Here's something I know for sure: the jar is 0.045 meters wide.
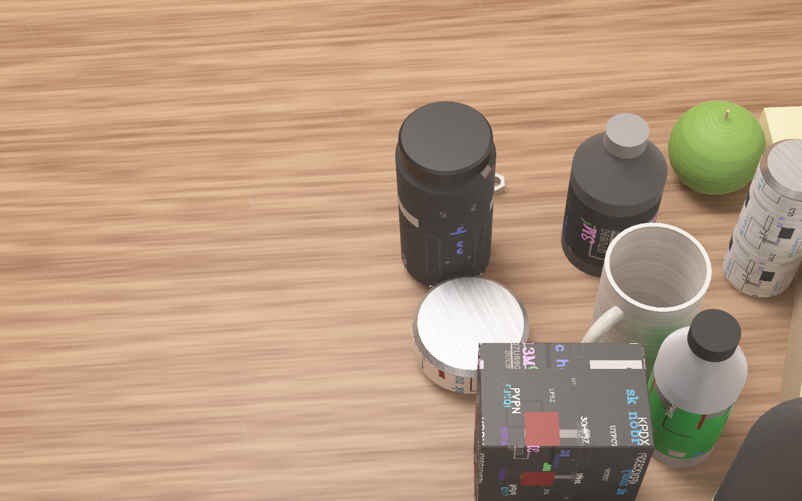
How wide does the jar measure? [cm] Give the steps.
Physical span = 4.5 cm (from the question)
No estimate is needed, so the answer is 4.5 cm.
